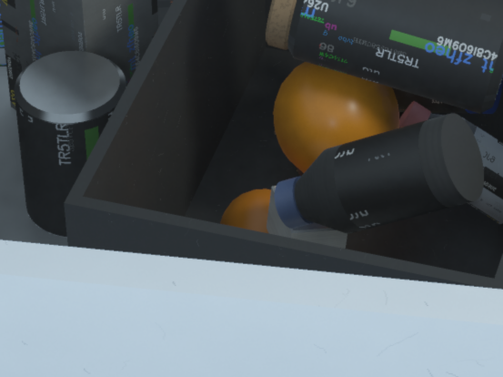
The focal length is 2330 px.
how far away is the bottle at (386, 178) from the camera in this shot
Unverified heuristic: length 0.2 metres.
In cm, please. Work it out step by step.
Physical size ≈ 12.7 cm
Edge pixels: (277, 207), (479, 152)
Apparent size = sqrt((479 - 277)^2 + (207 - 152)^2) = 209 px
Distance = focal length * physical size / apparent size = 2330 * 12.7 / 209 = 141.6 cm
